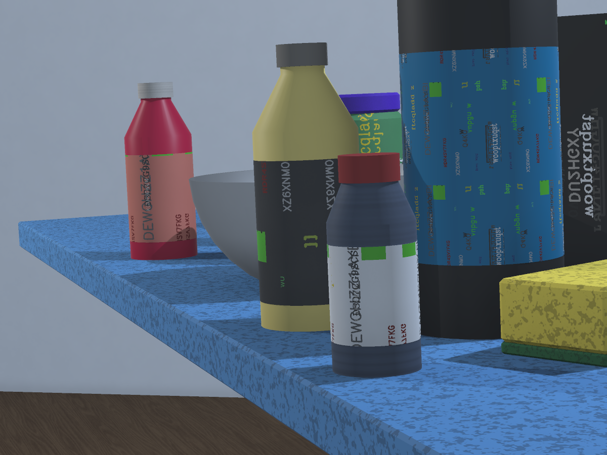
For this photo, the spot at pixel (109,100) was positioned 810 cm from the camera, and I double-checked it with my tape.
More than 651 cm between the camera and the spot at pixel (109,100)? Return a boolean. True
